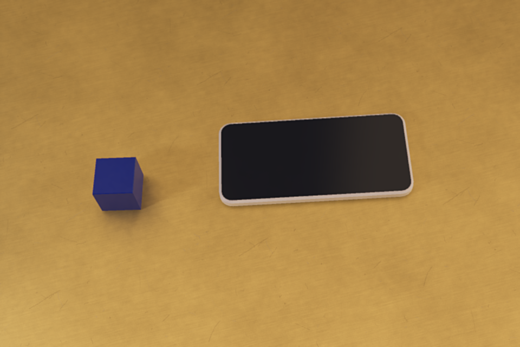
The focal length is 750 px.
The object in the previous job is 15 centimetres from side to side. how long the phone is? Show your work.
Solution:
Distance: about 60.9 cm
Edge pixels: (219, 165), (409, 154)
Apparent size = sqrt((409 - 219)^2 + (165 - 154)^2) = 190 px
Physical size = distance * apparent size / focal length = 60.9 * 190 / 750 = 15.4 cm
